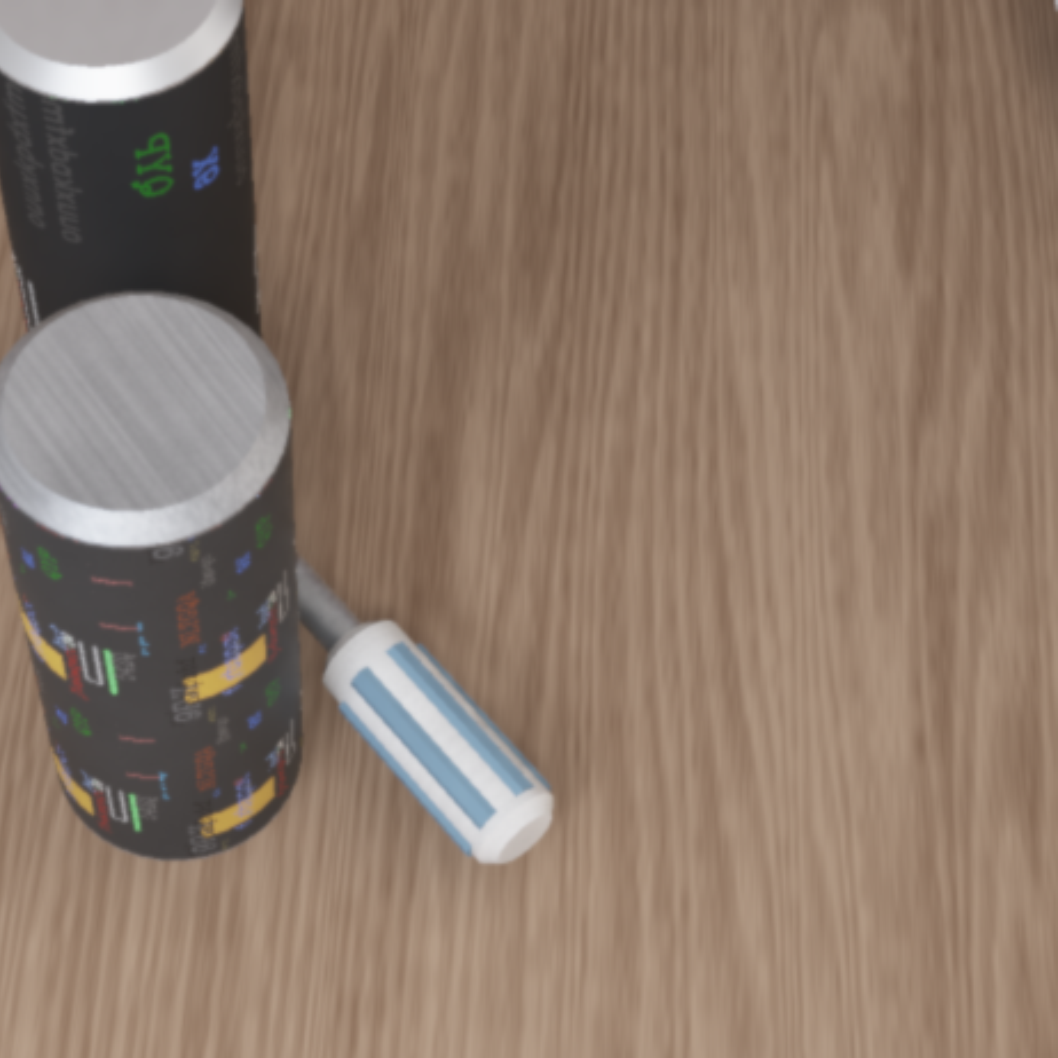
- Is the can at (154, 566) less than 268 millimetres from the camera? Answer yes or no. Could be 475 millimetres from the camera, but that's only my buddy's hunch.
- no
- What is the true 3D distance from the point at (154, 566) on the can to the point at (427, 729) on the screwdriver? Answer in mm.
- 115 millimetres
